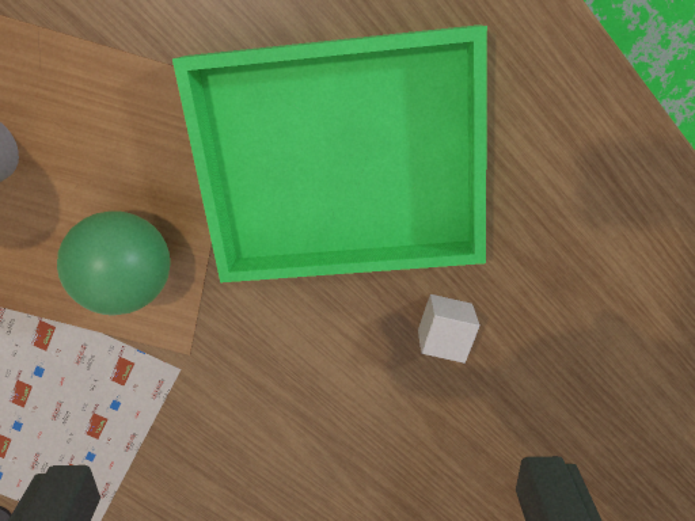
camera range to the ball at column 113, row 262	32.1 centimeters
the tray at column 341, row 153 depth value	35 centimeters
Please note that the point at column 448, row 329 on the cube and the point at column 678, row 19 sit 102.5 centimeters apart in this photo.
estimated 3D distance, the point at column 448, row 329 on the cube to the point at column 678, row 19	102.5 centimeters
